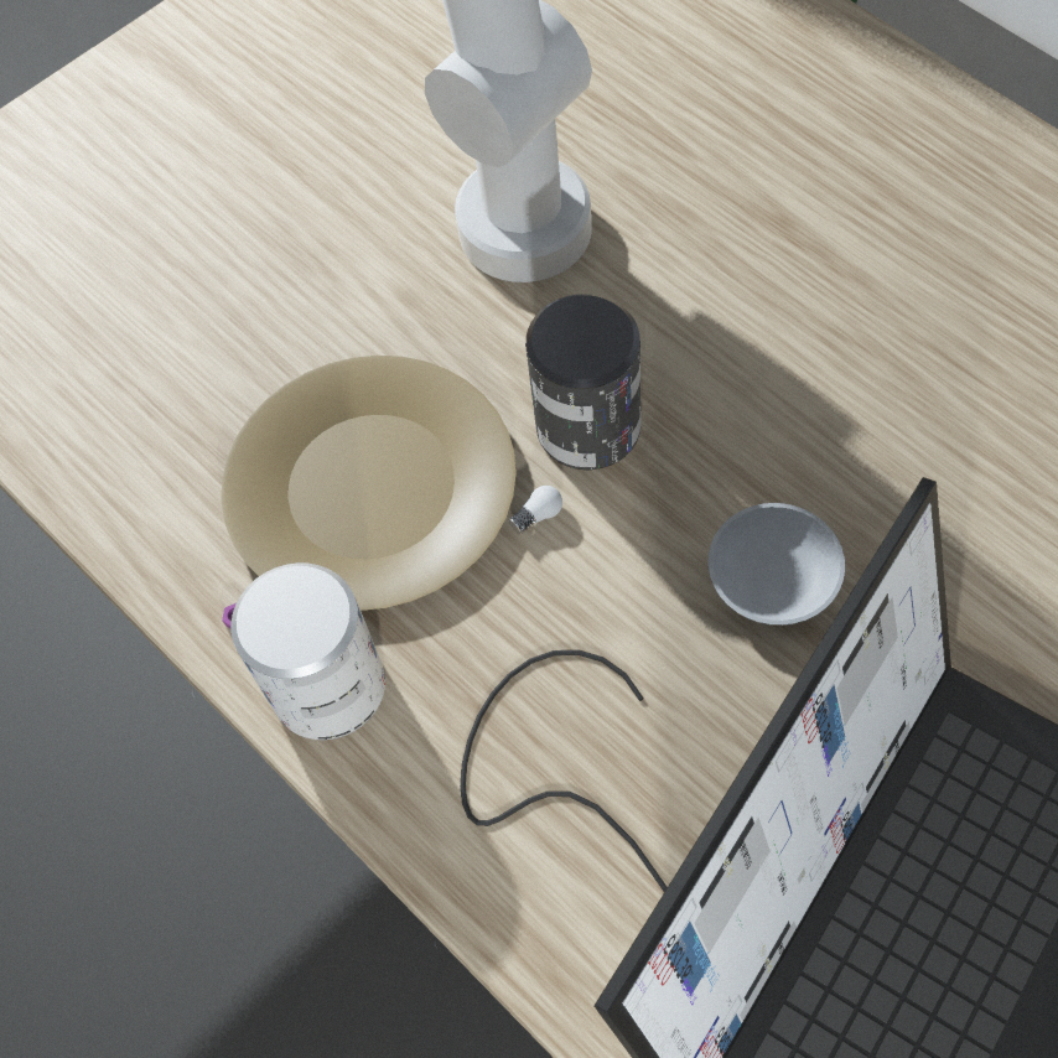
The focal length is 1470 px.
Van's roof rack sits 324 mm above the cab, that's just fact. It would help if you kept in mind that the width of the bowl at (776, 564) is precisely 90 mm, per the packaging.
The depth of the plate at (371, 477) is 1039 mm.
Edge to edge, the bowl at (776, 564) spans 90 mm.
